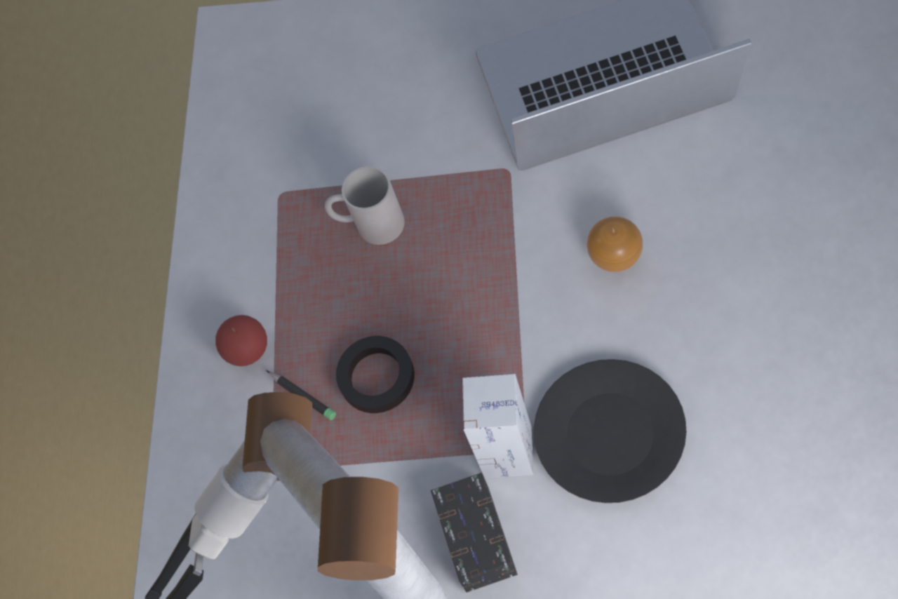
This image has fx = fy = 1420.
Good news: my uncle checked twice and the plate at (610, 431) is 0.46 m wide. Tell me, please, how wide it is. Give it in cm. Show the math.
Actual span: about 46.0 cm (from the question)
There's nothing to calculate: the width is 46.0 cm.
